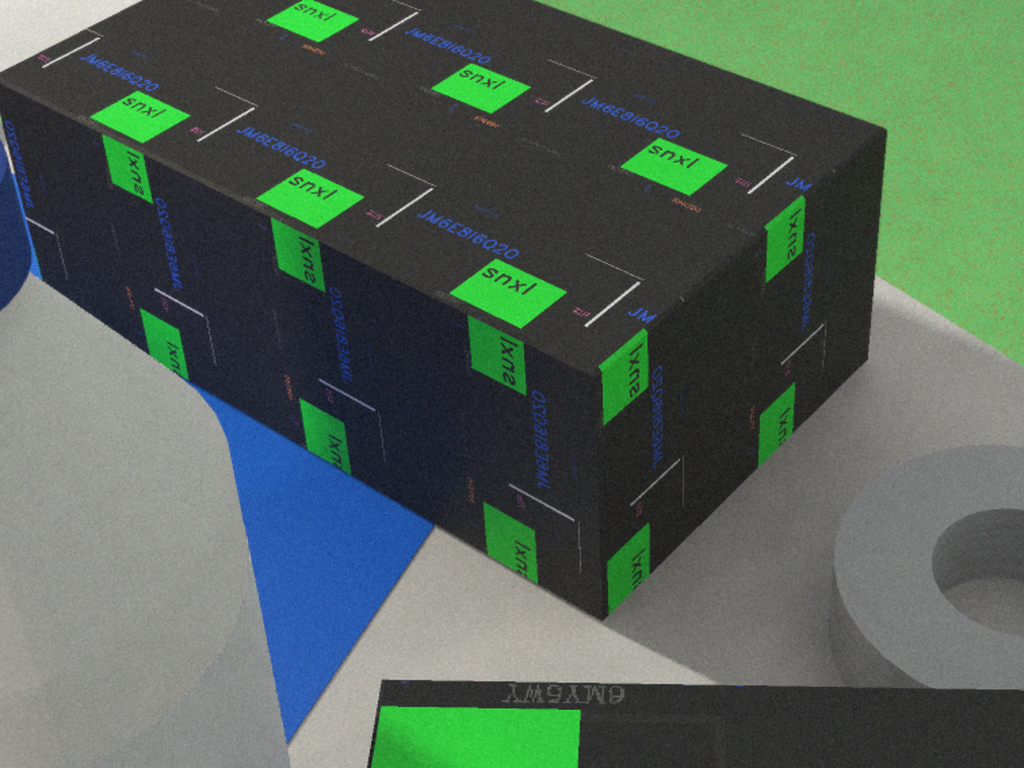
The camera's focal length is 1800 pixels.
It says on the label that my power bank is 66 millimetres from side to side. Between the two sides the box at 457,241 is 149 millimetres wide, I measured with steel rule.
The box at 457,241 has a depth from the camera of 448 millimetres.
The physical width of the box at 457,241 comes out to 149 millimetres.
